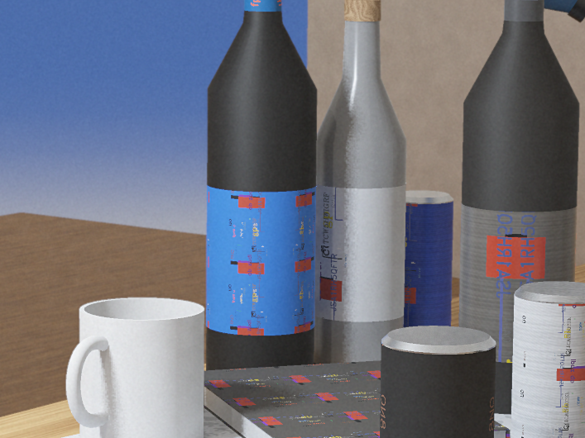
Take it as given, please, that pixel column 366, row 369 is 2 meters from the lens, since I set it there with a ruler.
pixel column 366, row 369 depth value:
2 meters.
